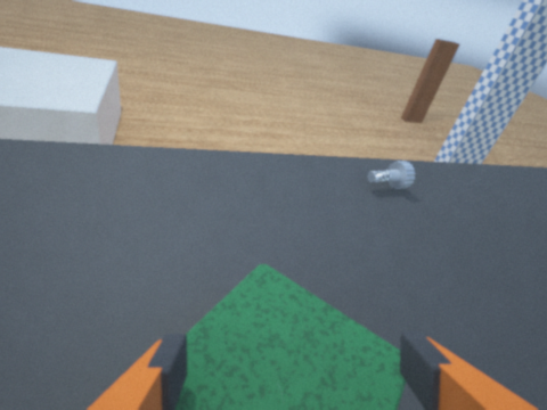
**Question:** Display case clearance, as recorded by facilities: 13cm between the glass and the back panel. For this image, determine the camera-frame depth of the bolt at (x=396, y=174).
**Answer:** around 28.2cm

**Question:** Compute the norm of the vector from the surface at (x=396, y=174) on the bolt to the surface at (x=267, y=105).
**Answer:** around 196.6cm

